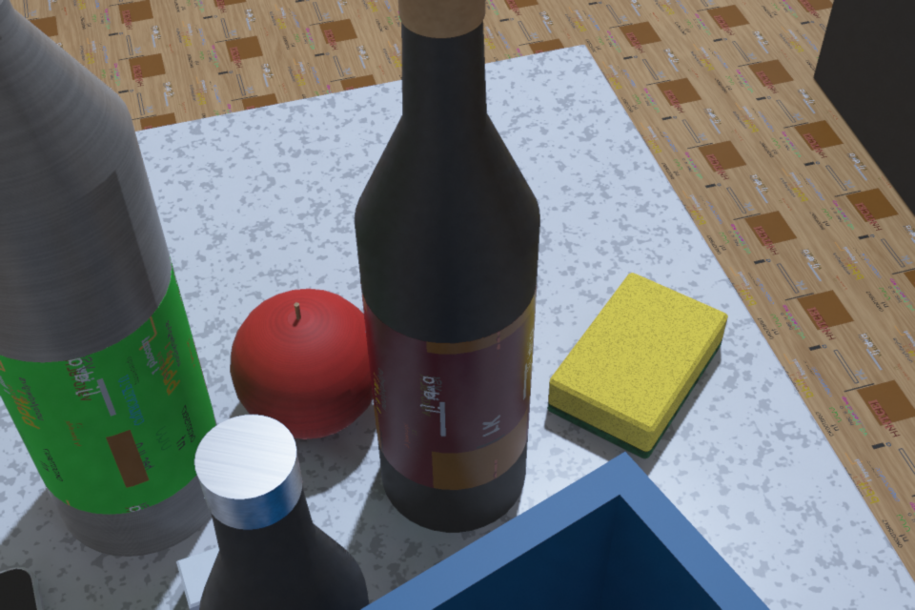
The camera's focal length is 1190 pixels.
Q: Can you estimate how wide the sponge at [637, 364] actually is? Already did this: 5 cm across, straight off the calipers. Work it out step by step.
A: True size = 5.0 cm (given)
Answer: 5.0 cm
